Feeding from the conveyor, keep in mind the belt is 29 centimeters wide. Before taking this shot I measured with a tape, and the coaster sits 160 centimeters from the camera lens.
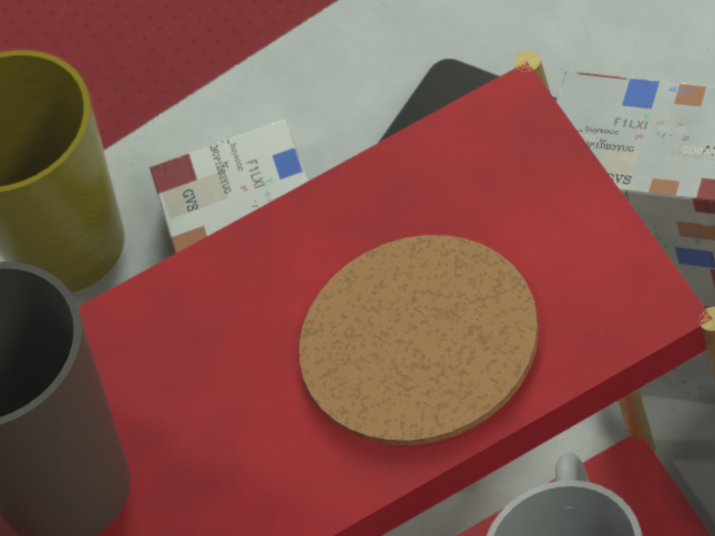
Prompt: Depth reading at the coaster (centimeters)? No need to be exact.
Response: 160 centimeters

